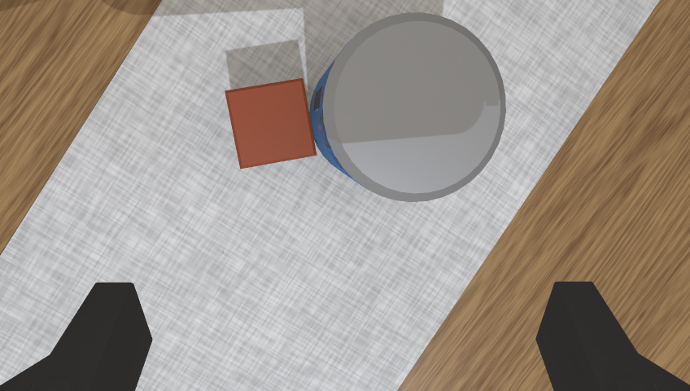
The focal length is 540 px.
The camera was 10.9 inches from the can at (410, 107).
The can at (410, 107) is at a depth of 10.9 inches.
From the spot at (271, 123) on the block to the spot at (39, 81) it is 7.1 inches.
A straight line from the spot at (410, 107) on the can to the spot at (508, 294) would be 9.6 inches long.
